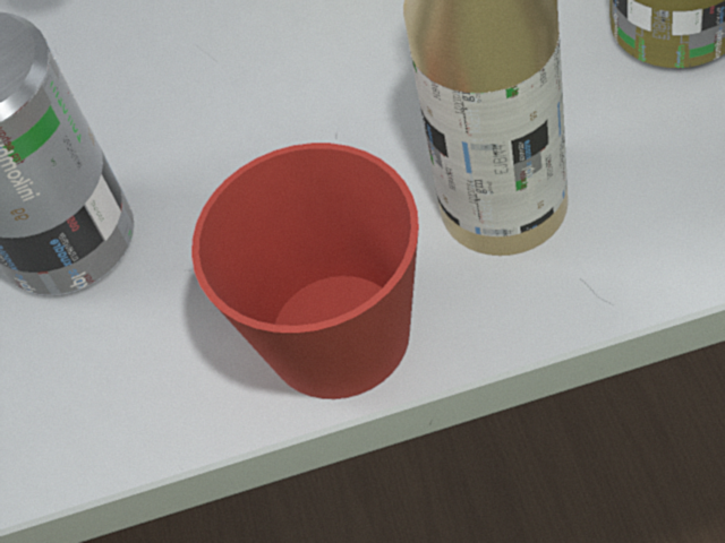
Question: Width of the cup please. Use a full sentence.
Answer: The physical width of the cup comes out to 3.4 inches.

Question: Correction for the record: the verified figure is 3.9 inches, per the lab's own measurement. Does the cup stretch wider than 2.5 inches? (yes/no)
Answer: Yes.

